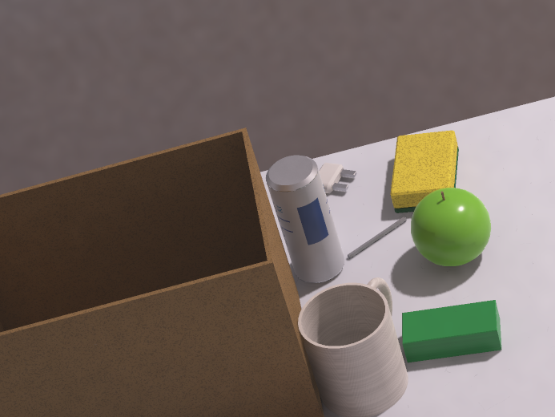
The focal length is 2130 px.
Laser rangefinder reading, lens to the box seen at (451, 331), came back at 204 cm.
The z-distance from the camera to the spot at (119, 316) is 190 cm.
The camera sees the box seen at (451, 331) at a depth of 204 cm.
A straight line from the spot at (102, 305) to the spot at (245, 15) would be 76 cm long.
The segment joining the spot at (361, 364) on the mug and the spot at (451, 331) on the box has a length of 11 cm.
